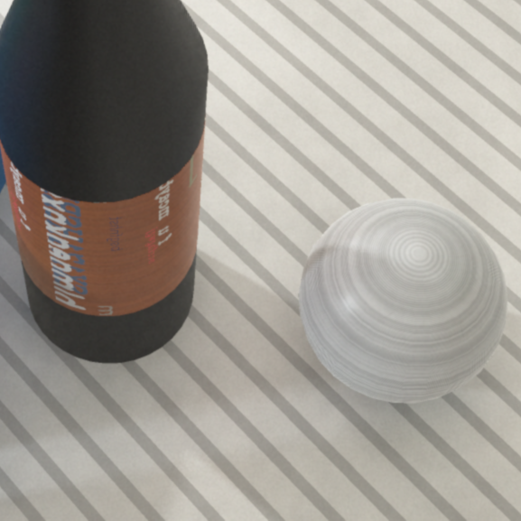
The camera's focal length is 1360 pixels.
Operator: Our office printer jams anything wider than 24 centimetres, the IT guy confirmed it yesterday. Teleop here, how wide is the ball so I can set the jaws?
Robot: 6.5 centimetres
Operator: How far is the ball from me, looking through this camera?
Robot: 41.2 centimetres
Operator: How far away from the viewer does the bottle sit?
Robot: 34.1 centimetres
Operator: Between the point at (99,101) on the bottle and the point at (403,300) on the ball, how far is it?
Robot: 12.9 centimetres
